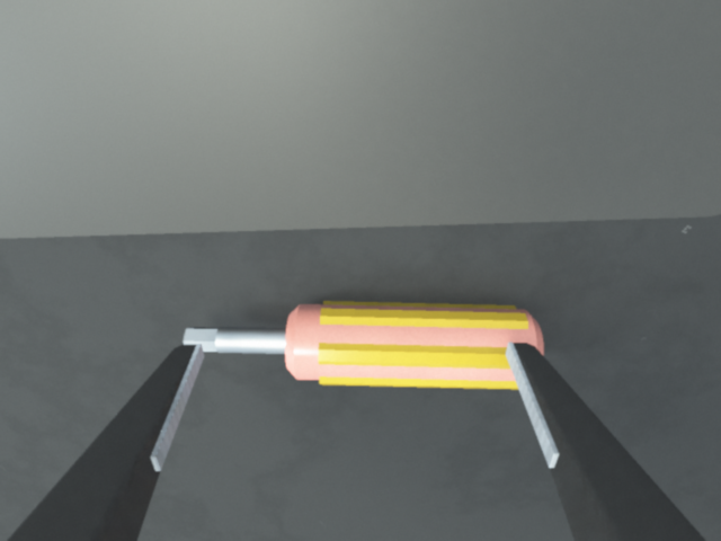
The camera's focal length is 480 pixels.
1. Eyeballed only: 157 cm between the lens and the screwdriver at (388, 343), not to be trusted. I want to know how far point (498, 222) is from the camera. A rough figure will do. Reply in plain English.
Maybe 14 cm.
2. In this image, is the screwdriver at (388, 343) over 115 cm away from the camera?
no
